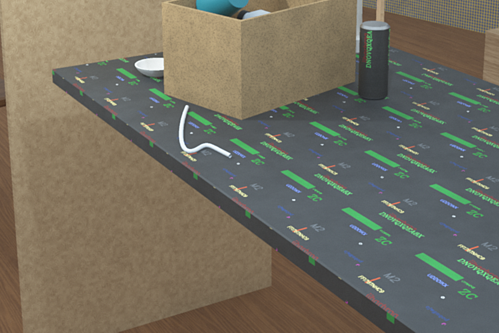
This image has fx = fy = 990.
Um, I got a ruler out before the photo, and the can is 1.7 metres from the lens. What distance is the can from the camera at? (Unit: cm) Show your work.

Distance: about 170.0 cm, as given
No estimate is needed, so the answer is 170.0 cm.
